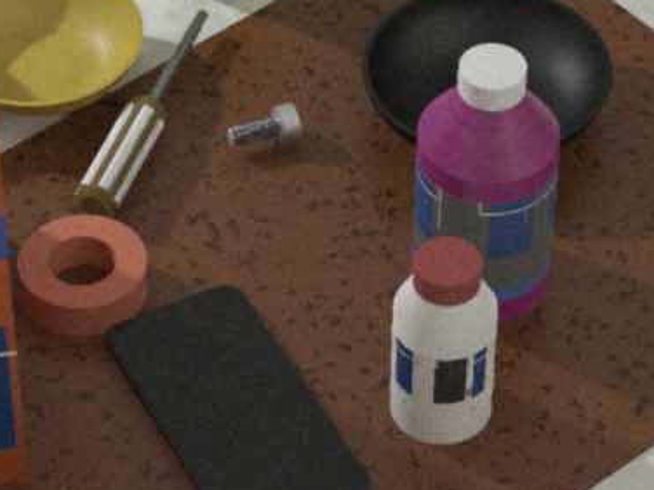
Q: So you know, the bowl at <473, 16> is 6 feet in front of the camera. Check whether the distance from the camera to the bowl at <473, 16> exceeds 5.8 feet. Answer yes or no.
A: yes
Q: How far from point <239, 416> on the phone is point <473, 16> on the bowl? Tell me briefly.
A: 1 foot
